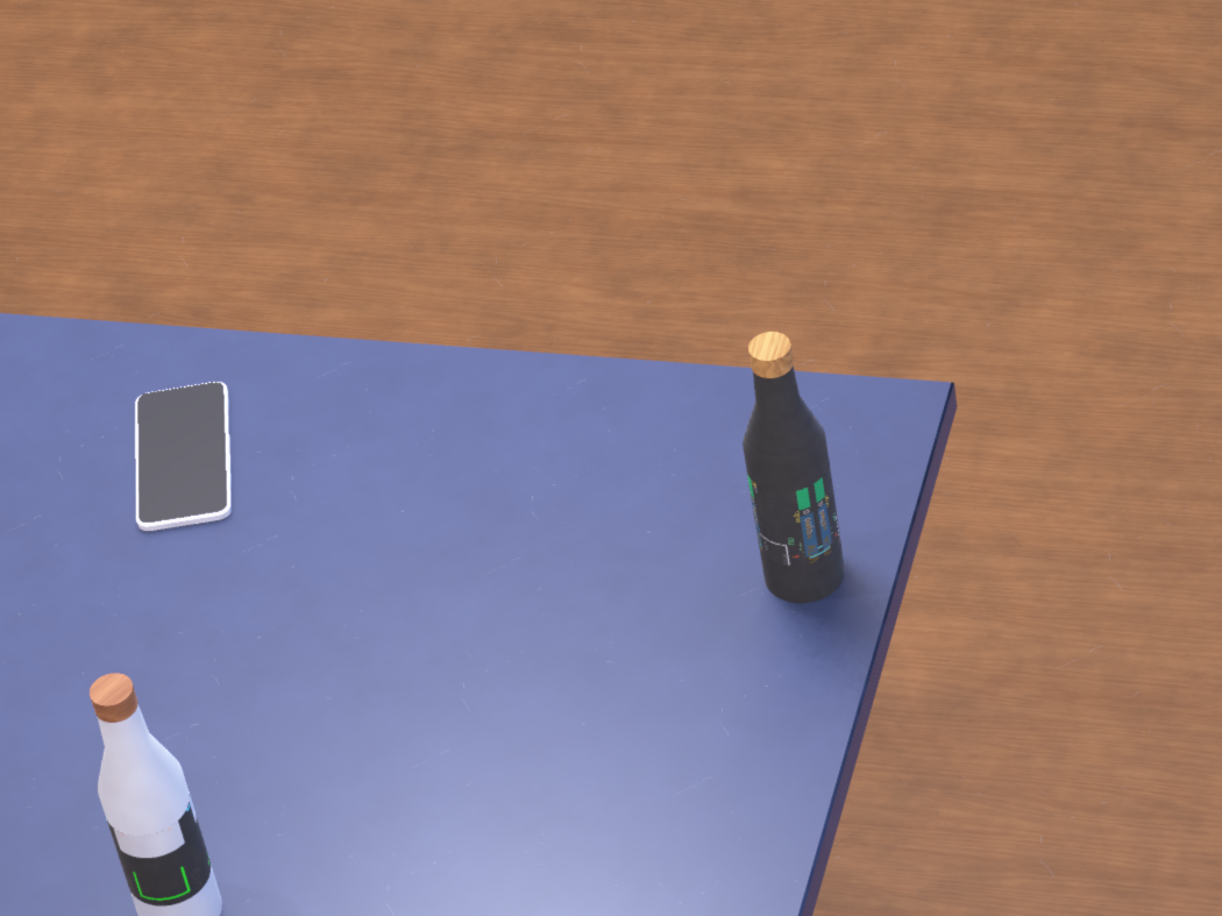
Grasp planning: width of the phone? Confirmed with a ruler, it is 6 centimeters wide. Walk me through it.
Real size ≈ 6.0 cm (your figure)
So the width is 6.0 cm.
